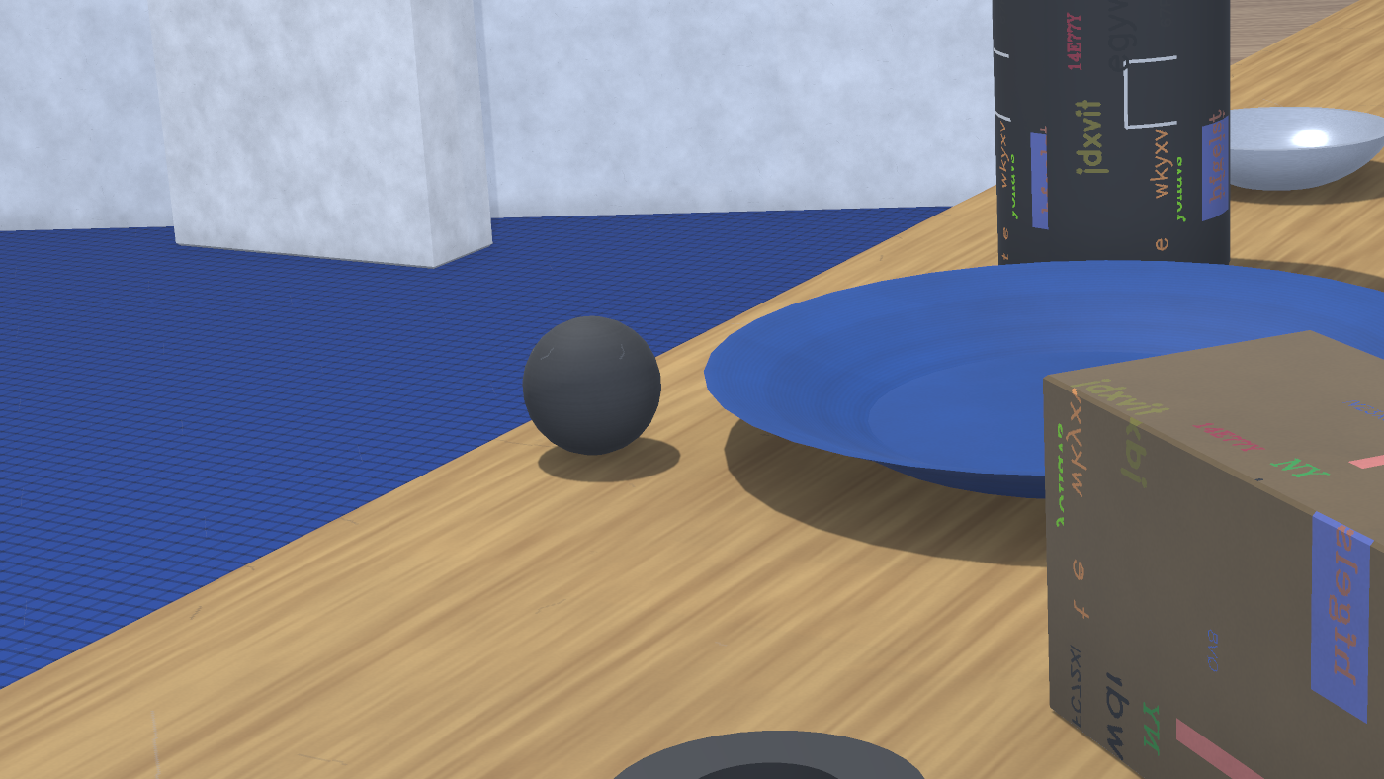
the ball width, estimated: 3.9 centimetres
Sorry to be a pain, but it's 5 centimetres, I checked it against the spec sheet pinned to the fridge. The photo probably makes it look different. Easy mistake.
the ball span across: 5 centimetres
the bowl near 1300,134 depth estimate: 137.8 centimetres
